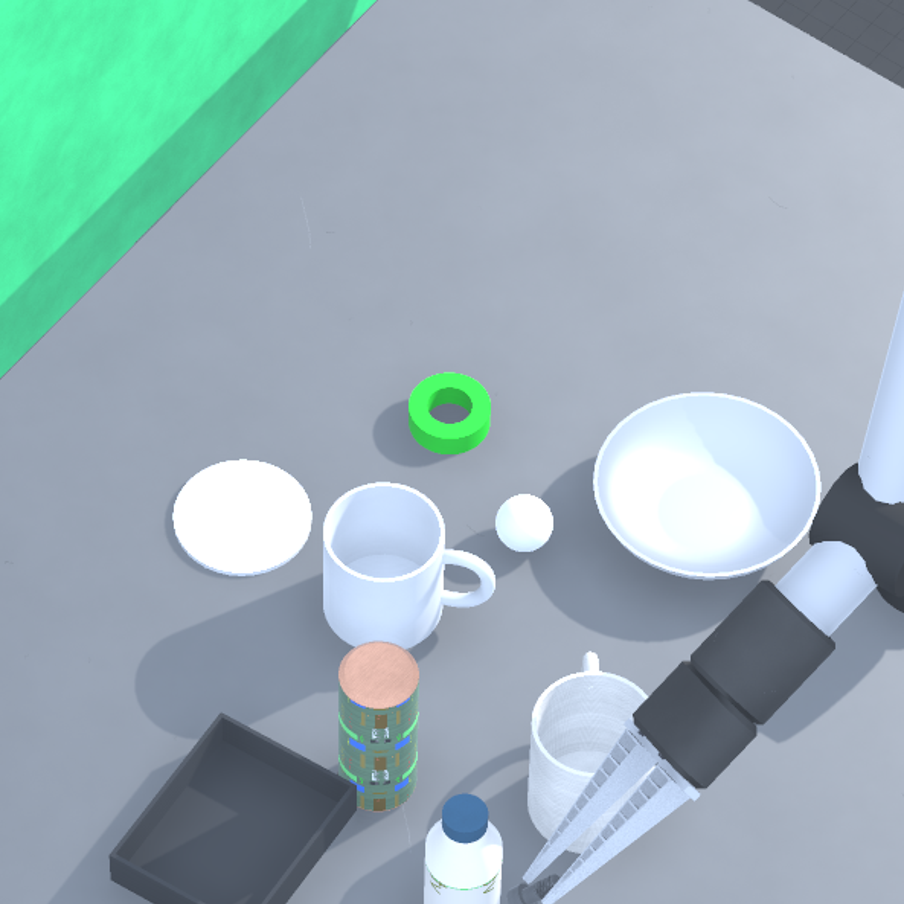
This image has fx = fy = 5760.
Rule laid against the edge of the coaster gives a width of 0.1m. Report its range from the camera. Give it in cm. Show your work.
True span = 10.0 cm (as stated)
Edges: (174, 518), (311, 518)
Span in pixels = 311 - 174 = 137 px
Depth = focal length * true span / span in pixels = 5760 * 10.0 / 137 = 420.4 cm
